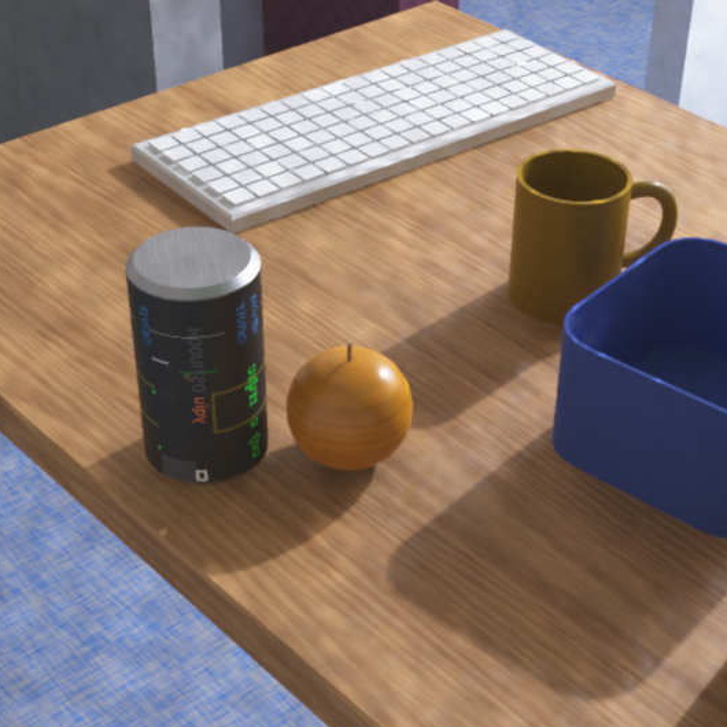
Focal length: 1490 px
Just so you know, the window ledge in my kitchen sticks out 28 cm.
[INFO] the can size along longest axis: 13.2 cm
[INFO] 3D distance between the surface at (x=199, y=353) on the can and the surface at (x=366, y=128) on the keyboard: 40.3 cm
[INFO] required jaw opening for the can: 6.4 cm
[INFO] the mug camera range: 87.6 cm
